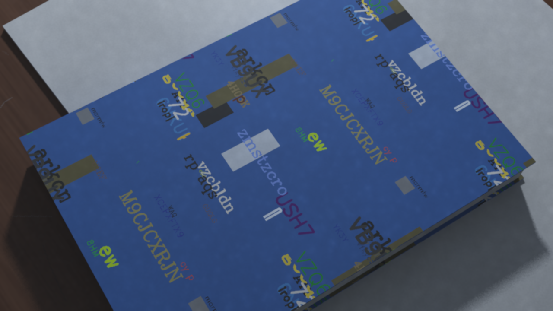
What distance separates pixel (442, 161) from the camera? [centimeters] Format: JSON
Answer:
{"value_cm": 32.5}
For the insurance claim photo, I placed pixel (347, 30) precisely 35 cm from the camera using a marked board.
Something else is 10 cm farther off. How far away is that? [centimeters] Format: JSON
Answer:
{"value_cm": 45}
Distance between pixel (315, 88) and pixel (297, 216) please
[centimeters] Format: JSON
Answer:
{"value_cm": 6}
